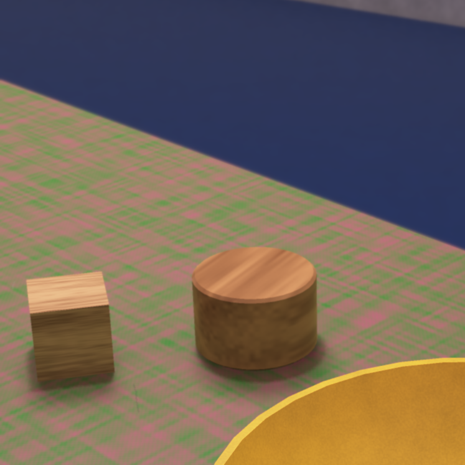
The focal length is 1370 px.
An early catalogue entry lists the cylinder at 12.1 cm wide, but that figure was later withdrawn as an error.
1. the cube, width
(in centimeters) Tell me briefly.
Looks like 3.1 cm.
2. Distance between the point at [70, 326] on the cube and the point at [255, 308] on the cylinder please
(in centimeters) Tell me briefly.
7.4 cm
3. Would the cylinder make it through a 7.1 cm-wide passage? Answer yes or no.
Yes
